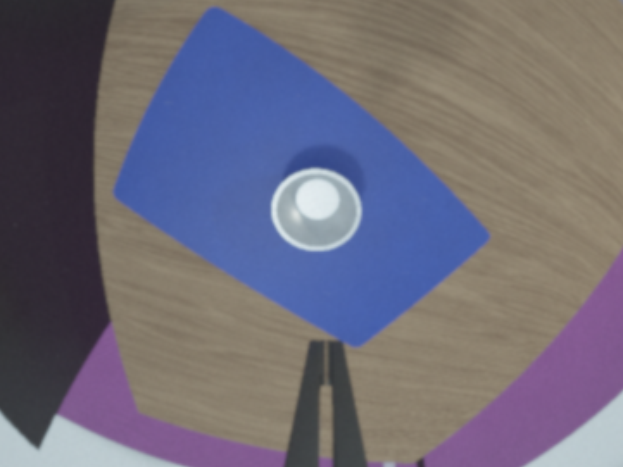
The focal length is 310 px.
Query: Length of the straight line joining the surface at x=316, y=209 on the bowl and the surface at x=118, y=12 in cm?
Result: About 32.8 centimeters
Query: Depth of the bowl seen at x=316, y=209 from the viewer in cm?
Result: About 33.7 centimeters
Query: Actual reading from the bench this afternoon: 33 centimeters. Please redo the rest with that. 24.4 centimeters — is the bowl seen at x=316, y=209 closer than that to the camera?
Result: No
